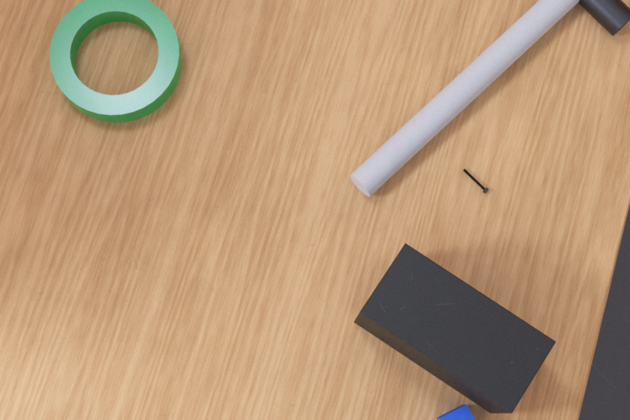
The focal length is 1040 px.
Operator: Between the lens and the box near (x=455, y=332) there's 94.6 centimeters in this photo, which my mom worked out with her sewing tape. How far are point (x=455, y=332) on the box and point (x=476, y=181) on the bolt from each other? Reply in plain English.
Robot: I get 19.9 centimeters.
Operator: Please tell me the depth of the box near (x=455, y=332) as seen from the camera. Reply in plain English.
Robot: The depth is 94.6 centimeters.
